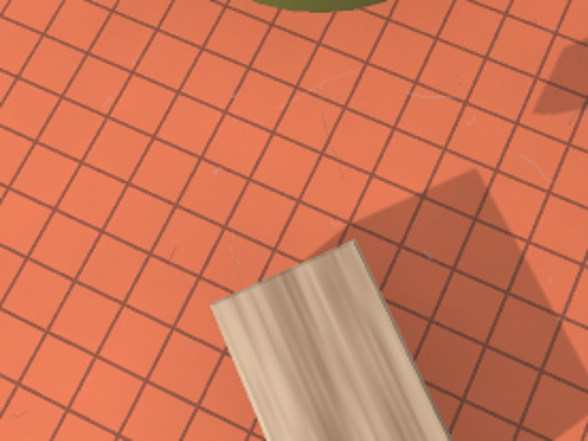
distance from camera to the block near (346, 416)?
15.9 centimetres
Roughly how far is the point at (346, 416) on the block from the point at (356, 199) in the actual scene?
6.2 centimetres
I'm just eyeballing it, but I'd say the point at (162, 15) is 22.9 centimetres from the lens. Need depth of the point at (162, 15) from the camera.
21.8 centimetres
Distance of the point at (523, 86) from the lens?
20.6 centimetres
